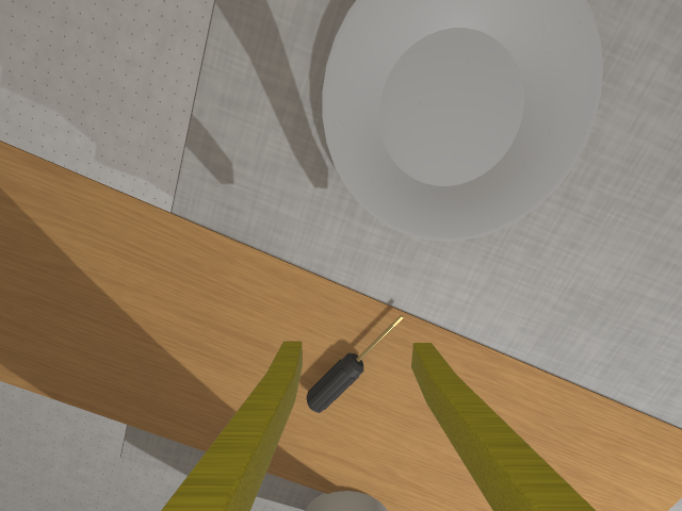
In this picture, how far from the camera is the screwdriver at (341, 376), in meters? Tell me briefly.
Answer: Roughly 0.209m.
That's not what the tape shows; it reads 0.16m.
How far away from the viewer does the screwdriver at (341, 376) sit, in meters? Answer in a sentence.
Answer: I'll go with the given 0.16m.
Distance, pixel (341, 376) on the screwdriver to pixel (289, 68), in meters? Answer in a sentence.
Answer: I get 0.169m.
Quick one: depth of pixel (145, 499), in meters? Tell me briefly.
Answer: 1.083m from the camera.
